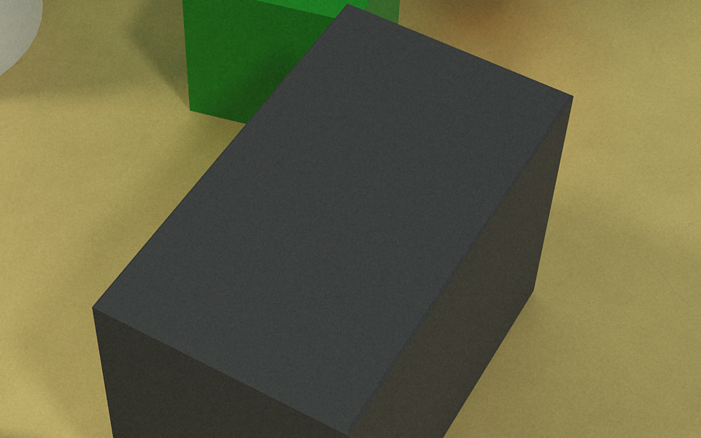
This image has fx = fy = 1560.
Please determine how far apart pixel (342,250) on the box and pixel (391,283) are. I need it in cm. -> around 1.5 cm
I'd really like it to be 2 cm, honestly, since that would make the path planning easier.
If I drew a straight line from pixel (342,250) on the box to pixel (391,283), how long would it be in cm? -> around 1.5 cm
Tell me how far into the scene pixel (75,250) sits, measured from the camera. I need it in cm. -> around 47.6 cm
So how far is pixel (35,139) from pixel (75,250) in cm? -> around 4.9 cm
